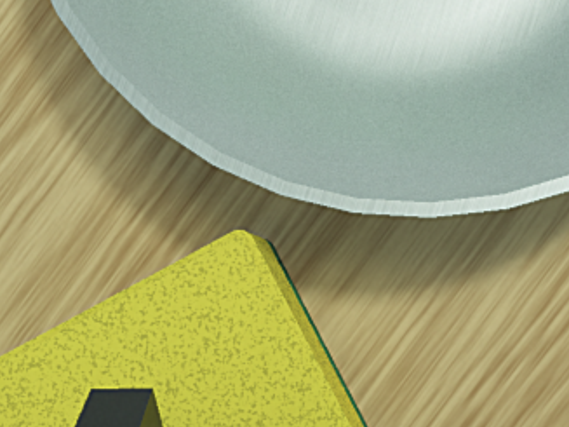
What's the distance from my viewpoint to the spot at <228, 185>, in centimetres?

18.7 cm

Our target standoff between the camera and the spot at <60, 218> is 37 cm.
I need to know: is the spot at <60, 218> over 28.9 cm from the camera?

no

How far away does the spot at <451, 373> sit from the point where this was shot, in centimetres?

17.1 cm

